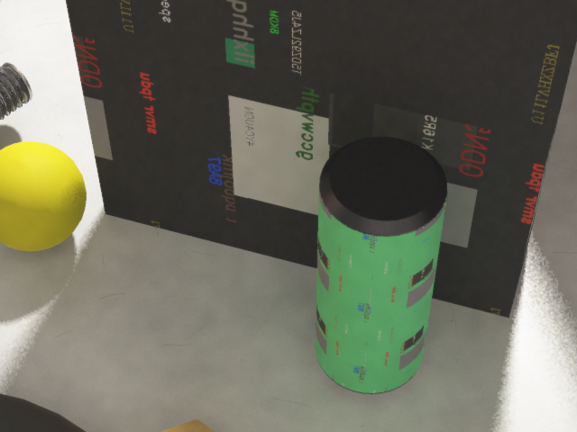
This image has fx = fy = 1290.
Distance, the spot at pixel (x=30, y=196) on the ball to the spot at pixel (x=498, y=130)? approx. 23.5 centimetres
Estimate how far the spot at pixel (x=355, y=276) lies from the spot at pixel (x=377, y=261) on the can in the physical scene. approx. 1.7 centimetres
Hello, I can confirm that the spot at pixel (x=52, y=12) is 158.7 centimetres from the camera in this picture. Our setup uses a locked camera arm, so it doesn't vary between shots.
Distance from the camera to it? 158.7 centimetres
